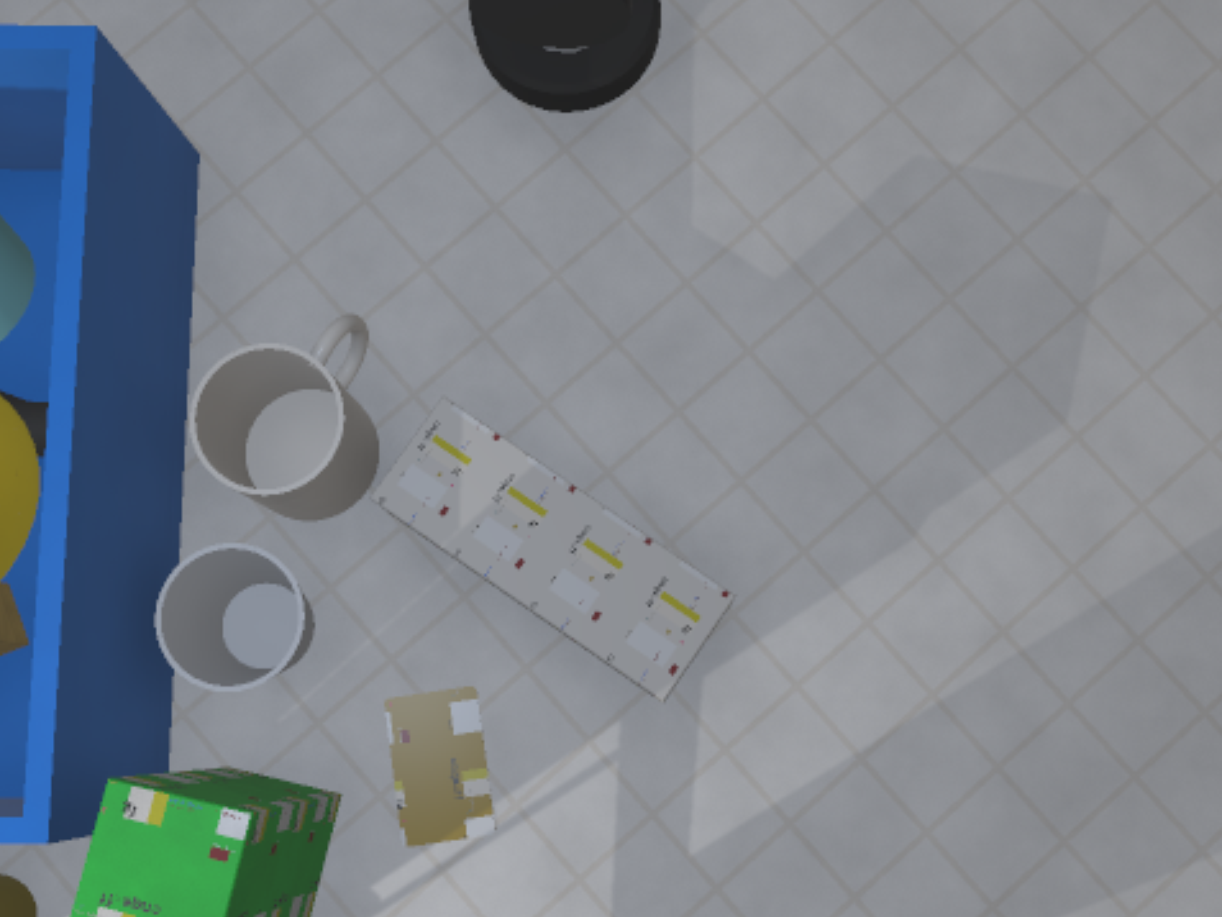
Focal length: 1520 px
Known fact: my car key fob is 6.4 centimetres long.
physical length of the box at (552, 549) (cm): 19.5
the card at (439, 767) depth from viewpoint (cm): 87.7
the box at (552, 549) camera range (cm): 82.1
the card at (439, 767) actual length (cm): 8.5
